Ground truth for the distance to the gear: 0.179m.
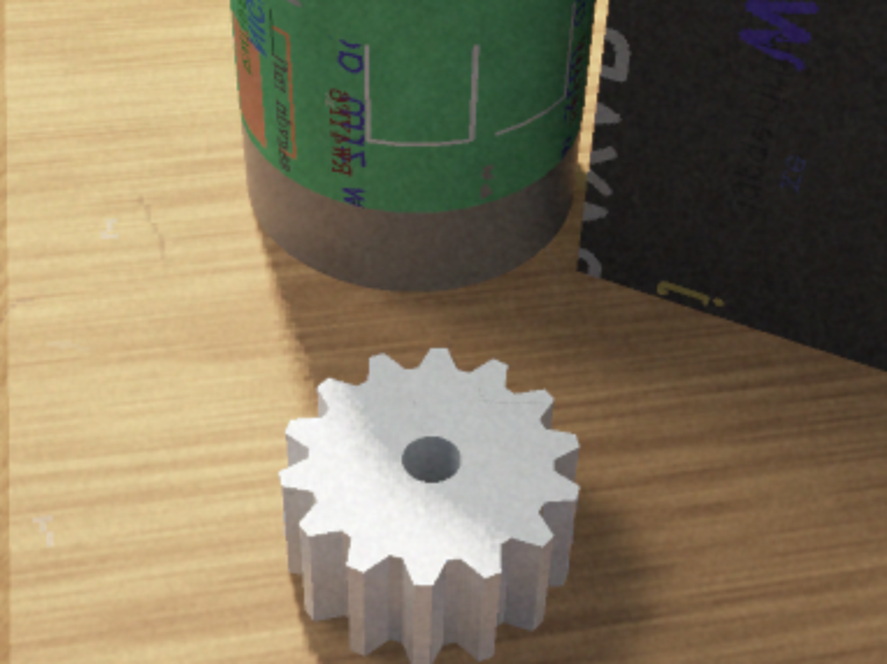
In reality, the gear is 0.033m wide.
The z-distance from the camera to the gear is 0.179m.
